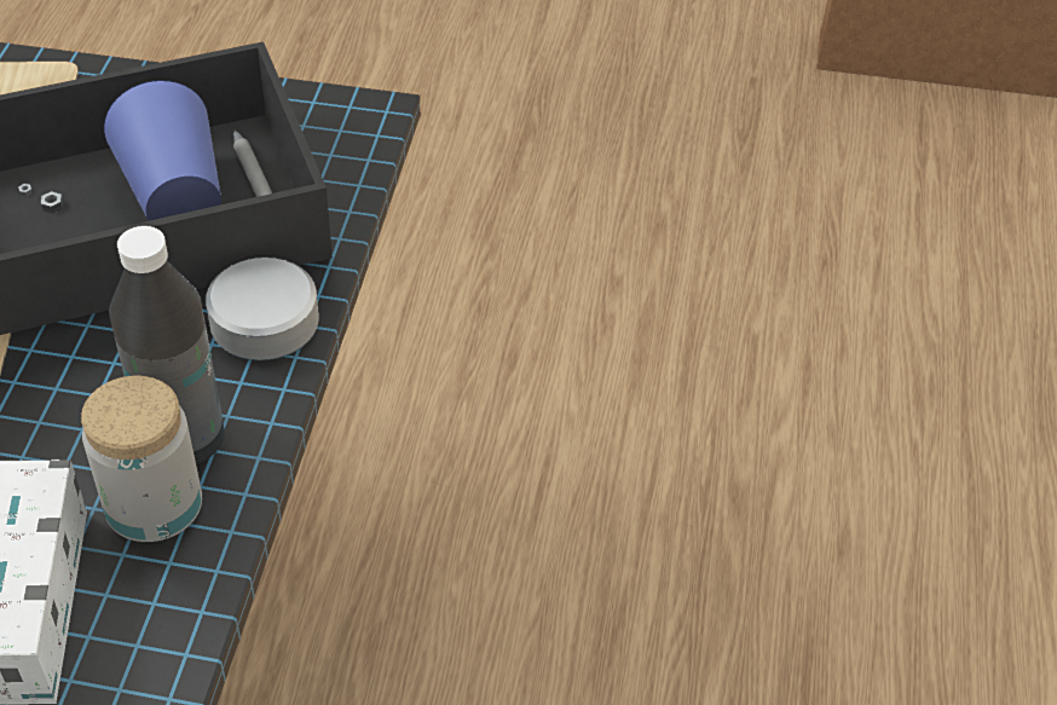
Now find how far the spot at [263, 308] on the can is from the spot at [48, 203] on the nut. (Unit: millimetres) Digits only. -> 241
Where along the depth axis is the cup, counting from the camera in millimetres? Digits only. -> 1199
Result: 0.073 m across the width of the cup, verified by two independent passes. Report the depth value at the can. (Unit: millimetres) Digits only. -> 1081
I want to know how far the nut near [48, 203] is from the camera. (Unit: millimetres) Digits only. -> 1184
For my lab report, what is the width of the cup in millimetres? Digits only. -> 73
